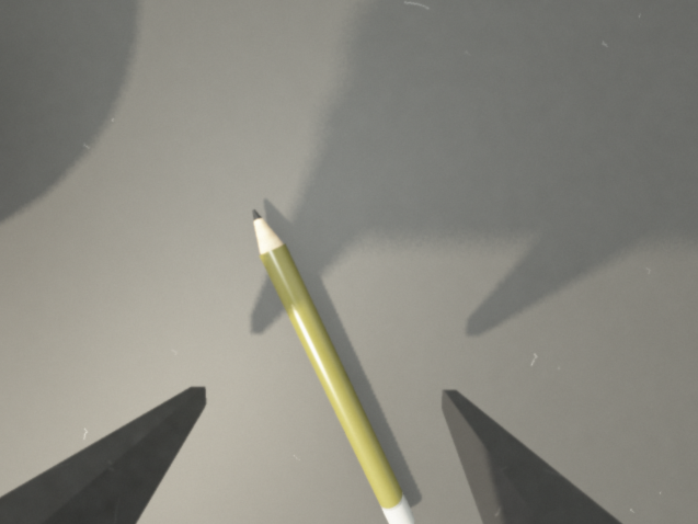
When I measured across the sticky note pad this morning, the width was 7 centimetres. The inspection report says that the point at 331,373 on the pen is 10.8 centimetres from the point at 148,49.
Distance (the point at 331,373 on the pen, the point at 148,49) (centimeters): 10.8
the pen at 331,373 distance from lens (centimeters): 10
